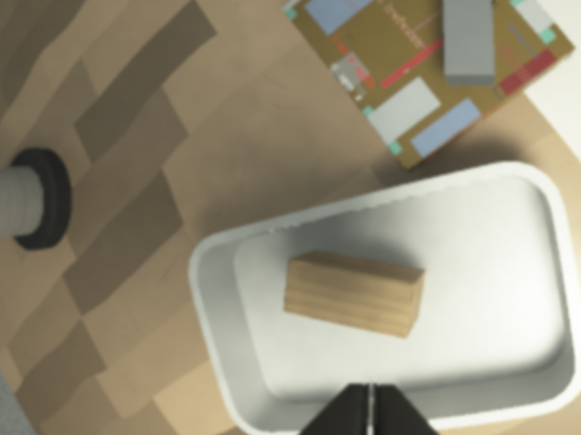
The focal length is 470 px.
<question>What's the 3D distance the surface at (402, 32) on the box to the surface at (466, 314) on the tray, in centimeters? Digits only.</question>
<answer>16</answer>
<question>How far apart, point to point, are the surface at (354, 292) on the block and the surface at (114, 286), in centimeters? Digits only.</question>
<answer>21.7</answer>
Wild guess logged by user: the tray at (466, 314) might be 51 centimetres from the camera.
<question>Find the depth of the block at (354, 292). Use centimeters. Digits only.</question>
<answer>22.9</answer>
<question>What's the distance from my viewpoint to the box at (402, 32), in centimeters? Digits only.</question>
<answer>23.3</answer>
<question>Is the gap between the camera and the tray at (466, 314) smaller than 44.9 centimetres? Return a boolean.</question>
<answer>True</answer>
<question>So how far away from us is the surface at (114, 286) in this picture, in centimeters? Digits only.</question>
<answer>35.8</answer>
